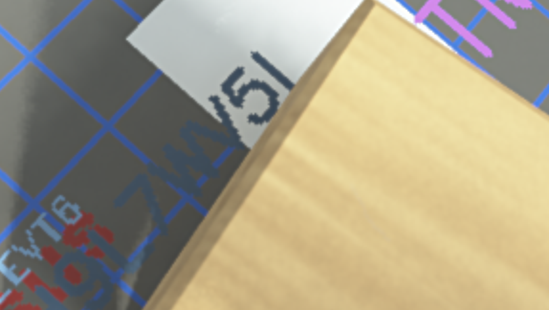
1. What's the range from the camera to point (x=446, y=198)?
Looks like 0.088 meters.
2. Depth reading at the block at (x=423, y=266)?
About 0.087 meters from the camera.
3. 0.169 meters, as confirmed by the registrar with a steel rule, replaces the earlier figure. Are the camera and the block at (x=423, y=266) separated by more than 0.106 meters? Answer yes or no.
Yes.
